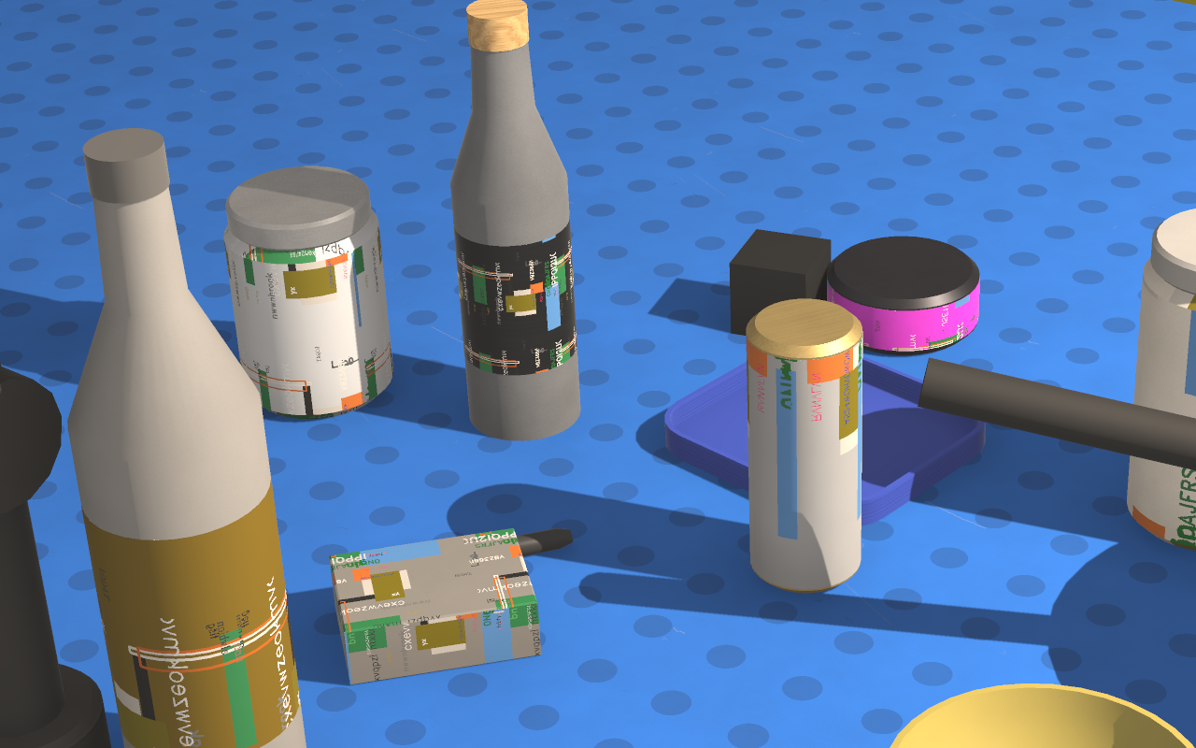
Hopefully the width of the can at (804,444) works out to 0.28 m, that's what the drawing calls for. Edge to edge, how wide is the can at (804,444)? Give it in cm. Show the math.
Distance ≈ 113.9 cm
Opposite edges: (748, 445), (861, 445)
Apparent size = 861 − 748 = 113 px
Focal length ≈ 2470 px
Physical size = distance × apparent size ÷ focal length = 113.9 × 113 ÷ 2470 = 5.2 cm
